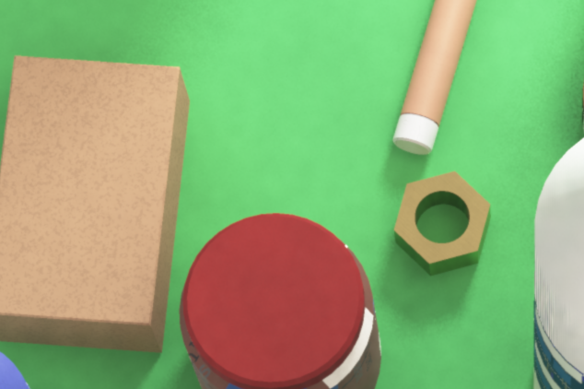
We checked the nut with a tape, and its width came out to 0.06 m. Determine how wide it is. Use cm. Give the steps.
Physical size = 6.0 cm (as stated)
There's nothing to calculate: the width is 6.0 cm.
